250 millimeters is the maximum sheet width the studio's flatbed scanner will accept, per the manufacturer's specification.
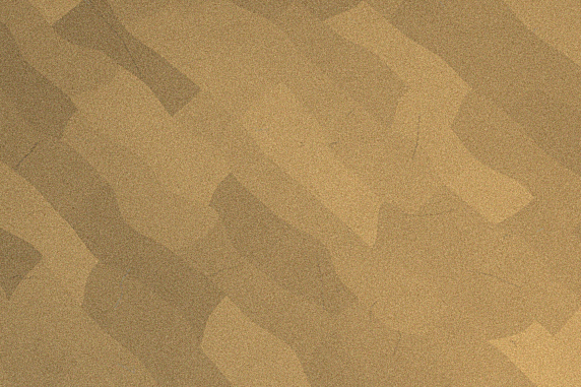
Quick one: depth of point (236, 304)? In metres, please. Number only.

0.978

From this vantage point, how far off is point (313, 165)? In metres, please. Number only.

1.009

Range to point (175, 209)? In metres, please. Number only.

0.994

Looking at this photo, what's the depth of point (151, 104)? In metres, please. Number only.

1.016

